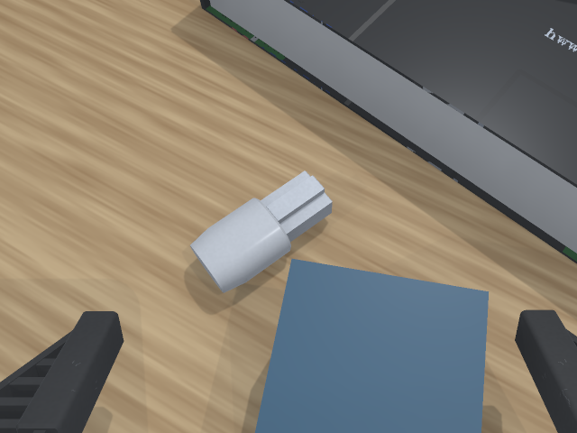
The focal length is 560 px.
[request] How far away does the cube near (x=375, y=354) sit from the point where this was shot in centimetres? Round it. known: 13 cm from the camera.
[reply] The answer is 13 cm.
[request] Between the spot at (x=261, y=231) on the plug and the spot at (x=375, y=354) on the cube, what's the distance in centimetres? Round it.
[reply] I get 6 cm.
